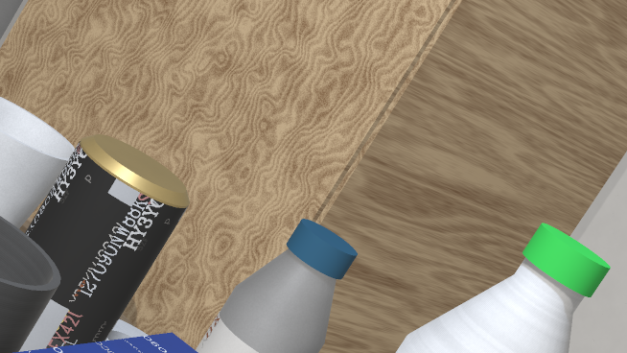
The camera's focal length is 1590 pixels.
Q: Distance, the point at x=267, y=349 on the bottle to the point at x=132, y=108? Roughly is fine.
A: Straight line: 12 inches.
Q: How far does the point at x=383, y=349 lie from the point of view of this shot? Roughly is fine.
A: It's 38 inches away.
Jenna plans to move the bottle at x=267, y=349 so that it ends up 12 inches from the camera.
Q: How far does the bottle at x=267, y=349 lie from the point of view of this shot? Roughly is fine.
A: The depth is 28 inches.
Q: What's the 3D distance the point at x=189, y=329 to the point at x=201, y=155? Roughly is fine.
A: The distance is about 4 inches.
